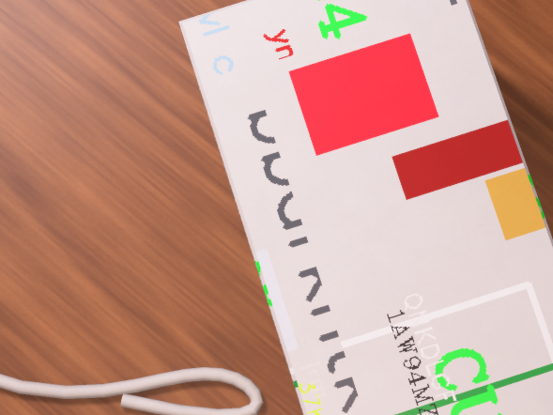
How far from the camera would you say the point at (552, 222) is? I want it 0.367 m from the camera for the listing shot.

0.424 m, roughly.

